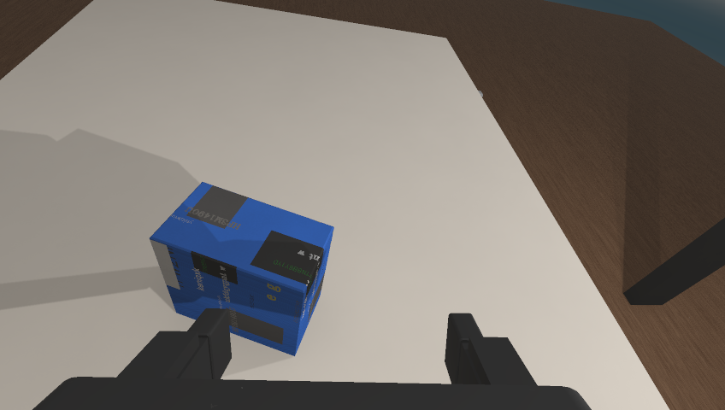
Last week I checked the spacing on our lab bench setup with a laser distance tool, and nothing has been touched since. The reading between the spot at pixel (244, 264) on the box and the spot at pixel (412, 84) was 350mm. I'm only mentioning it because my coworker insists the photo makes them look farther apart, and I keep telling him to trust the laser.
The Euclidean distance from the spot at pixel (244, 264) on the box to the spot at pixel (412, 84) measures 350mm.
